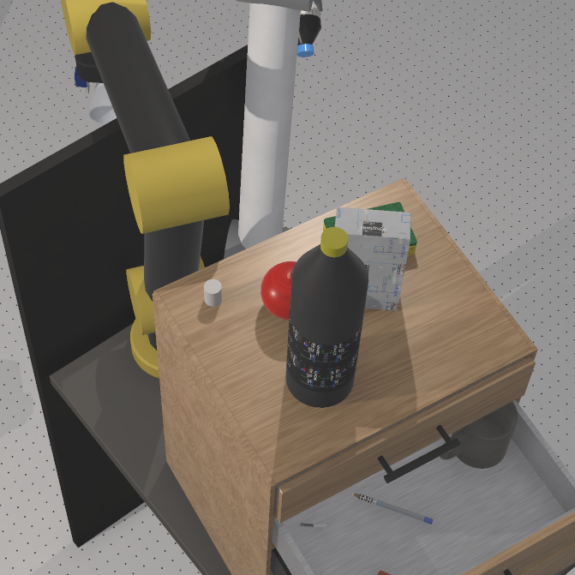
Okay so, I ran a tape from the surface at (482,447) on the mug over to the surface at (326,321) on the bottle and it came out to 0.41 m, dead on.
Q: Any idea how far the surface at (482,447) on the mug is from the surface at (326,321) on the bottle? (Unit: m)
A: 0.41 m
